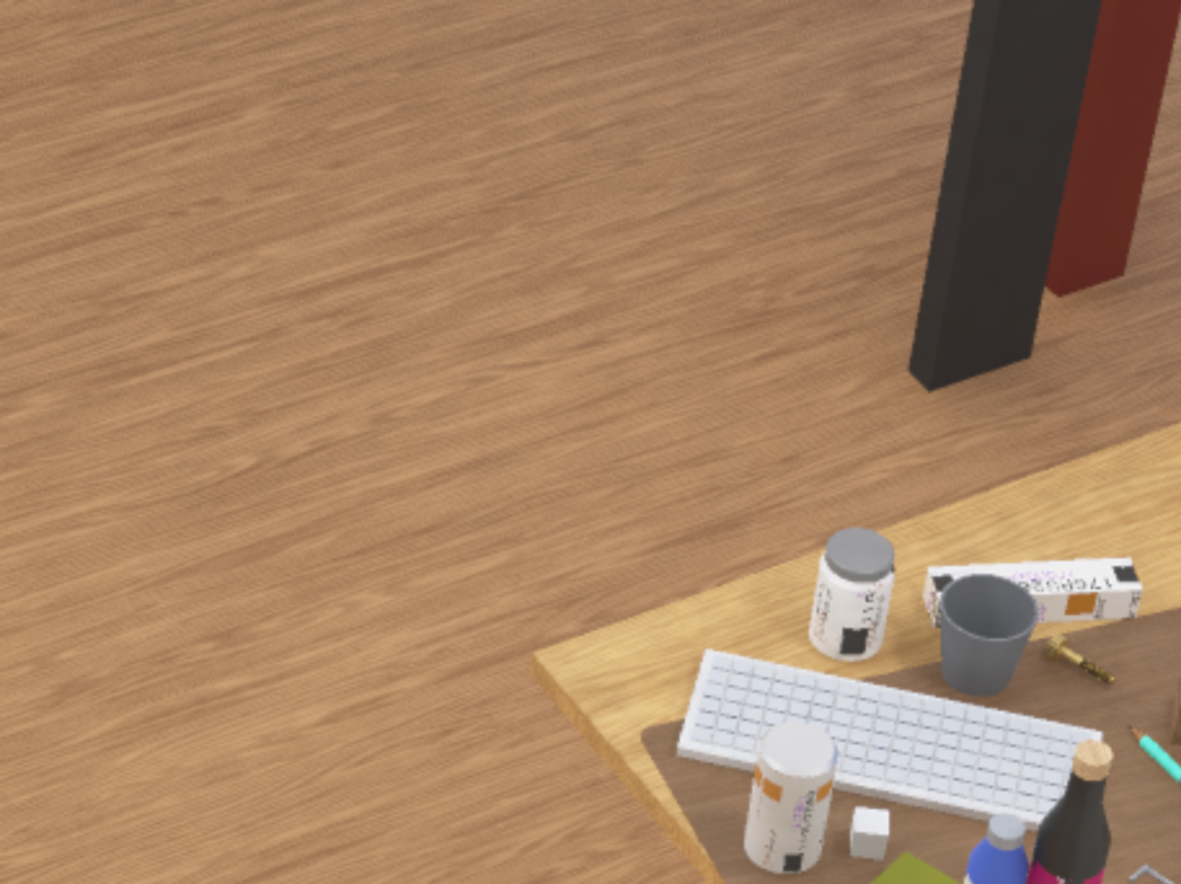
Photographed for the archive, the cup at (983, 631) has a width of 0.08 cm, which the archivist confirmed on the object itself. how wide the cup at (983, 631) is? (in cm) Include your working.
0.08 cm can't be right, so I'll go by the picture.
Distance from the camera ≈ 380.1 cm
Opposite edges: (941, 635), (1029, 635)
Apparent size = 1029 − 941 = 88 px
Focal length ≈ 4340 px
True size = distance from the camera × apparent size ÷ focal length = 380.1 × 88 ÷ 4340 = 7.7 cm
